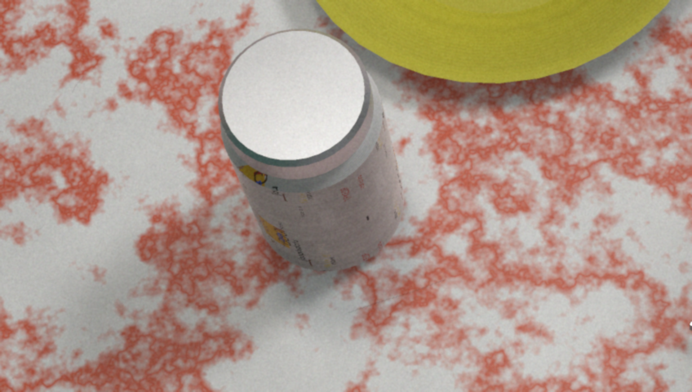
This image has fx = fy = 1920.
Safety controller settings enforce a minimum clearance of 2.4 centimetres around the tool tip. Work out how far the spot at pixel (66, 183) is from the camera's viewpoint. Approximately 83.6 centimetres
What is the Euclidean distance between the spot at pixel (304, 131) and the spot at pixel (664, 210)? Approximately 17.2 centimetres
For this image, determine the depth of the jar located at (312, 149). Approximately 70.7 centimetres
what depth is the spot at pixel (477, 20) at Approximately 83.5 centimetres
